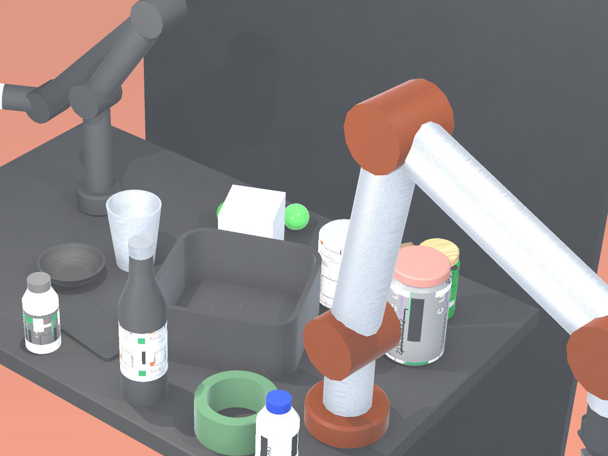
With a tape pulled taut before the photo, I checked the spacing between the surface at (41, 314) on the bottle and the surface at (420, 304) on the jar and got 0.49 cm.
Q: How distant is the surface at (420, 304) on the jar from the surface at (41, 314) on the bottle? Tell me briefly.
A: Roughly 0.49 metres. The 0.49 cm figure must have the wrong number or unit.
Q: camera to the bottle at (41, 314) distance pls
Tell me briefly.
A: Its depth is about 1.91 metres.
